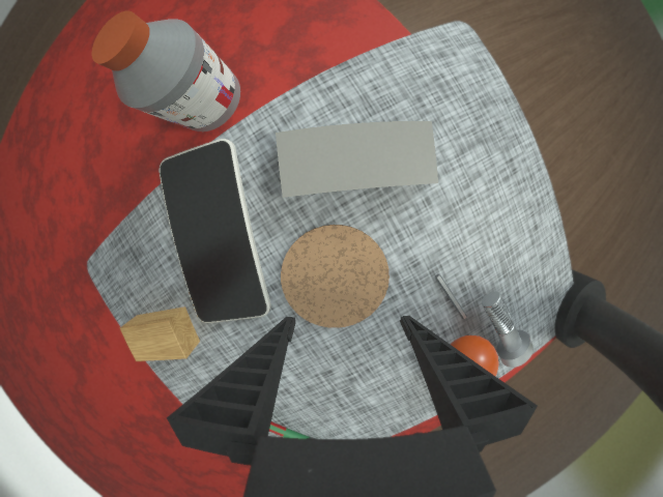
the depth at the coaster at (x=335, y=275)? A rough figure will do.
0.22 m
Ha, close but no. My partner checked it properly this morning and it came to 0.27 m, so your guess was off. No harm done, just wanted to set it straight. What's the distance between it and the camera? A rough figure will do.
0.27 m
